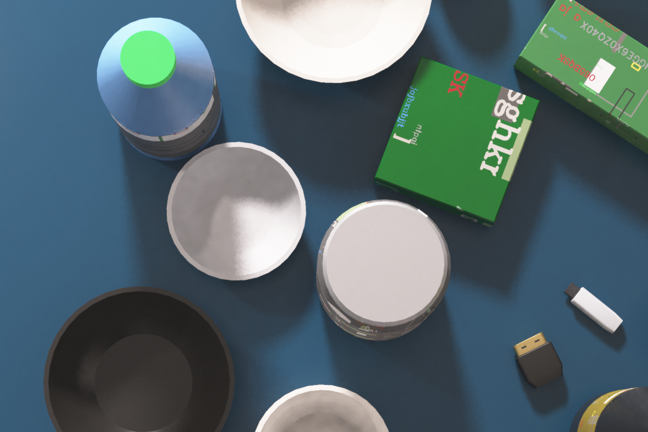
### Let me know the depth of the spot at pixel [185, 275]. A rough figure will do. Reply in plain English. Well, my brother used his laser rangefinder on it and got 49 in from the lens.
The depth of the spot at pixel [185, 275] is 49 in.

